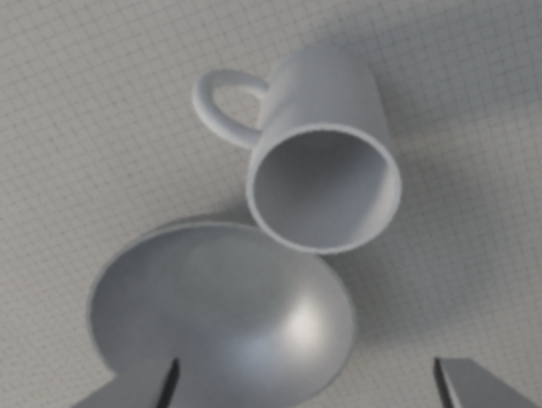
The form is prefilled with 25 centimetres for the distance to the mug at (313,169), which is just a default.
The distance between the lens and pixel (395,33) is 32.4 centimetres.
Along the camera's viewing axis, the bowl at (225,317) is 45 centimetres out.
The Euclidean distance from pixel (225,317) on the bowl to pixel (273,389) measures 6.2 centimetres.
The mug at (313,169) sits 34.7 centimetres from the camera.
